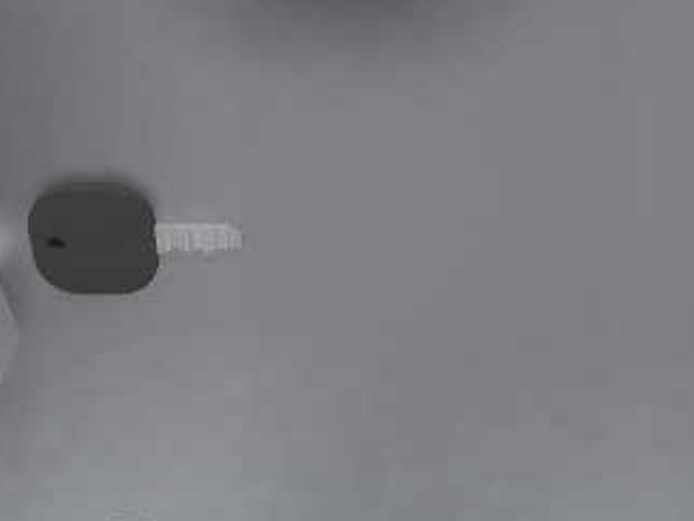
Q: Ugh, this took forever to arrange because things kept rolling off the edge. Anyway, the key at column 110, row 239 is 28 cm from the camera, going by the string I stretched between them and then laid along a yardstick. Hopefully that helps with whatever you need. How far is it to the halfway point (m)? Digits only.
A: 0.14
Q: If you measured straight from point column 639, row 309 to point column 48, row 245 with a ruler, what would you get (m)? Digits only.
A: 0.184
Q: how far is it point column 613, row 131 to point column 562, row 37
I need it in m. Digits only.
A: 0.034
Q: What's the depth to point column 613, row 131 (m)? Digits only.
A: 0.266
